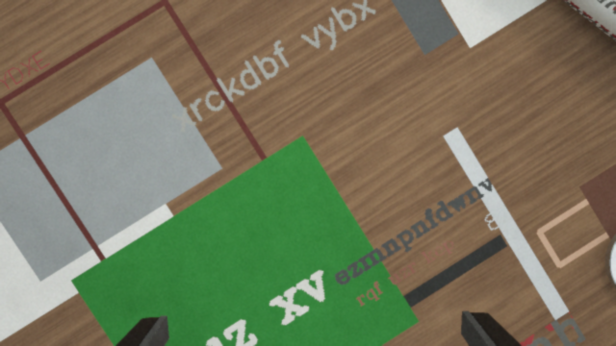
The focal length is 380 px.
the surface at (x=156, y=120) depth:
4.1 inches.
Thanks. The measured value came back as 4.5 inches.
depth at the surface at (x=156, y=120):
4.5 inches.
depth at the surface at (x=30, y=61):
4.4 inches.
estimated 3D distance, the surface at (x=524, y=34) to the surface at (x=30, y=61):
5.9 inches.
